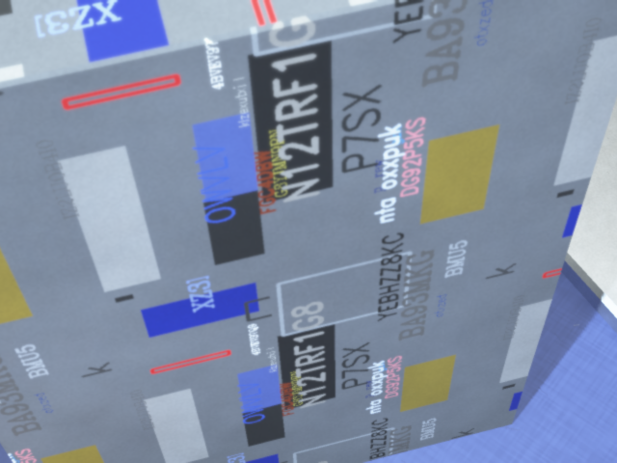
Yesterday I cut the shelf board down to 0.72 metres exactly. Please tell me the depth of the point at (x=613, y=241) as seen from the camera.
It's 0.41 metres away.
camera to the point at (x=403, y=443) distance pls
I'd estimate 0.37 metres.
